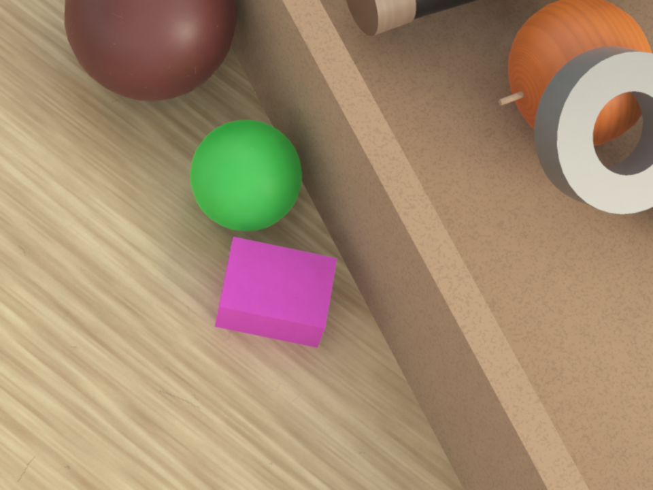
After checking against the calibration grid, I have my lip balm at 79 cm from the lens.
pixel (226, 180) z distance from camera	67.8 cm
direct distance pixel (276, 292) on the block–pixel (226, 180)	4.6 cm
